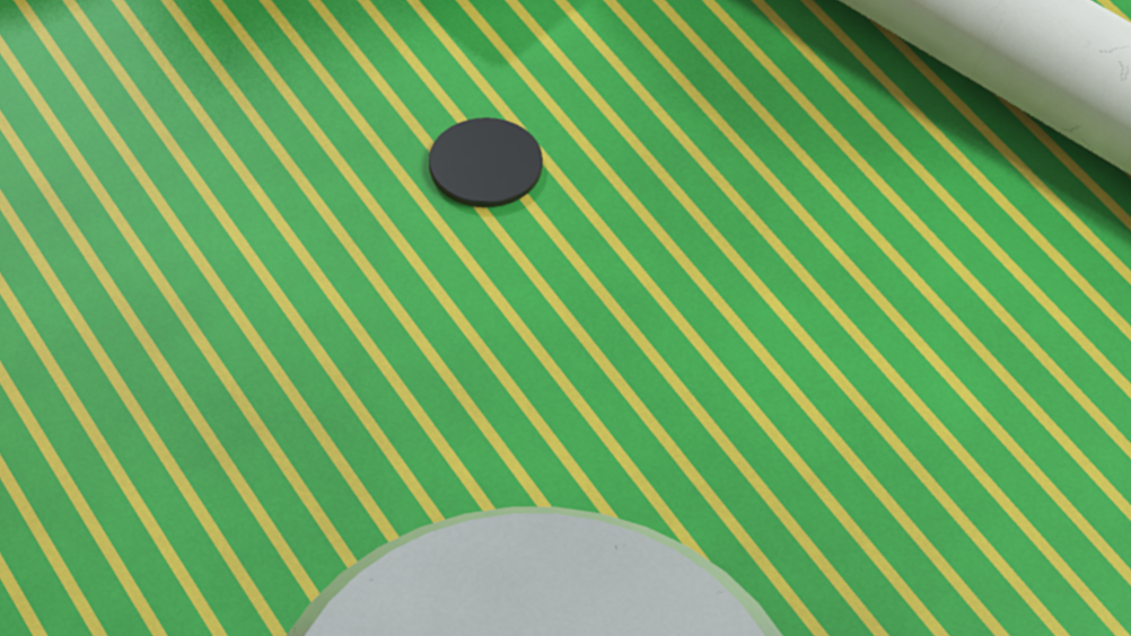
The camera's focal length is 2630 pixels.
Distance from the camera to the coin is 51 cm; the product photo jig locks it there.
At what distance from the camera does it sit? 51 cm.
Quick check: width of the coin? ~2.2 cm.
